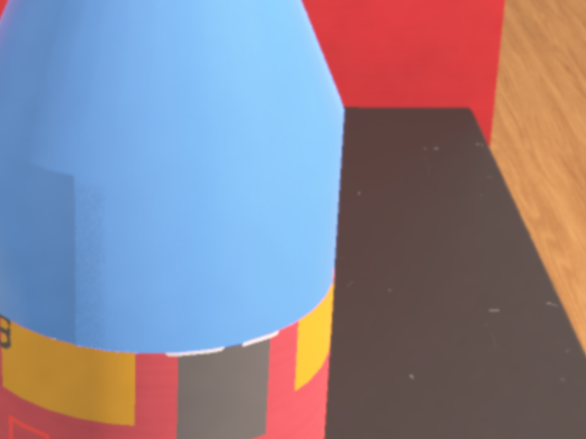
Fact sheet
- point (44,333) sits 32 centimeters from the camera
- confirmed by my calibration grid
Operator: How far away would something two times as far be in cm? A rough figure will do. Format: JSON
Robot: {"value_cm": 64}
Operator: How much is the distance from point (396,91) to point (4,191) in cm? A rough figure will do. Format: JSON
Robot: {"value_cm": 48}
